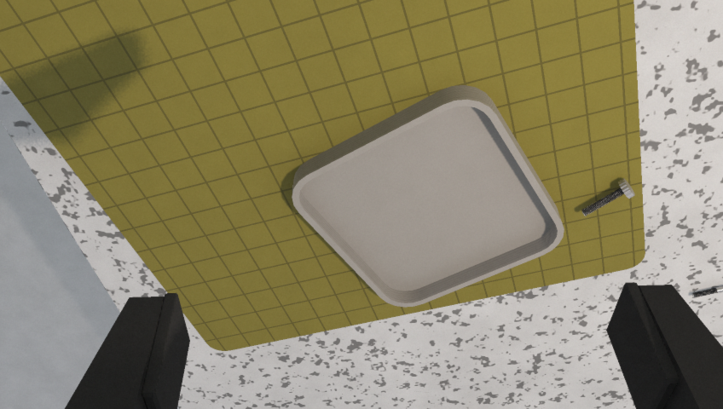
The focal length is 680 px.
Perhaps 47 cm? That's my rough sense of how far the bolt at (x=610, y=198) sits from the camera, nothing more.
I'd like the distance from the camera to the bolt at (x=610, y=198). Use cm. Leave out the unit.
40.7

